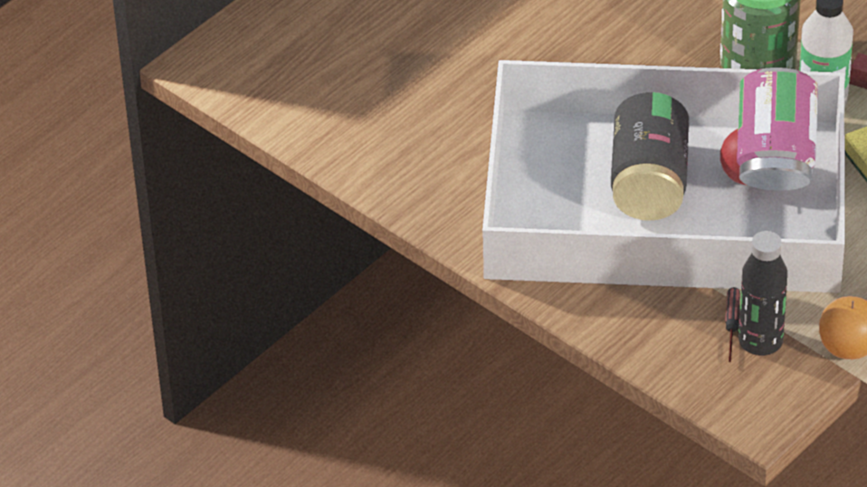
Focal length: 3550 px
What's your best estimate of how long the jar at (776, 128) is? Approx. 0.13 m
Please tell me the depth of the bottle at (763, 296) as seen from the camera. Approx. 3.65 m
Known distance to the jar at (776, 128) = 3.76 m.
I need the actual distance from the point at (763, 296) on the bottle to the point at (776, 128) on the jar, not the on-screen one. Approx. 0.21 m
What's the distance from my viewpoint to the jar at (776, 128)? 3.76 m
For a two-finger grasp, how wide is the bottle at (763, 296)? Approx. 0.05 m
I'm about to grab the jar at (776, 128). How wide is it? Approx. 0.08 m
